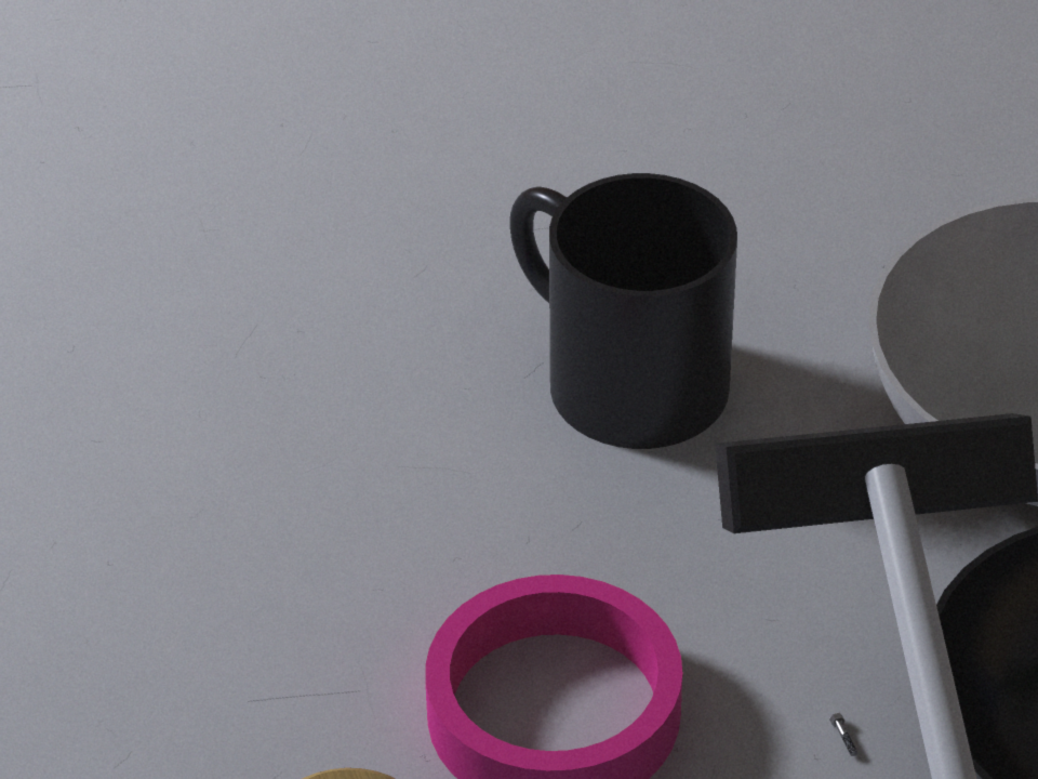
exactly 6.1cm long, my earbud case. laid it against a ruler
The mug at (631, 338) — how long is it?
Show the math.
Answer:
Distance from the camera ≈ 115.1 cm
Edges: (615, 175), (655, 447)
Span in the image = √((655 - 615)² + (447 - 175)²) = 275 px
Focal length ≈ 2850 px
Physical span = distance from the camera × span in the image / focal length = 115.1 × 275 / 2850 = 11.1 cm
